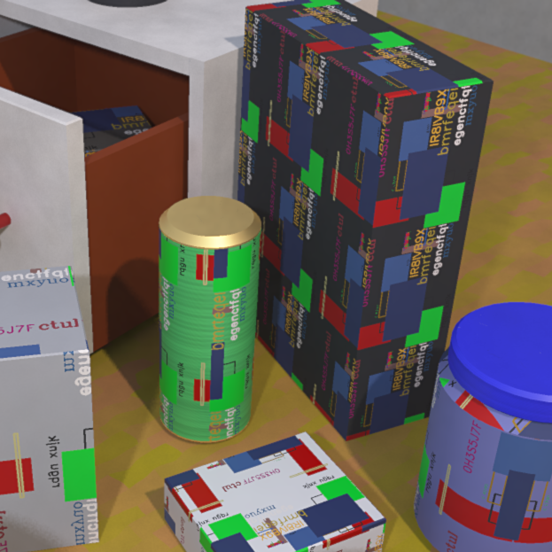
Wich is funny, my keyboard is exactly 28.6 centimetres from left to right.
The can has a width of 5.1 centimetres.
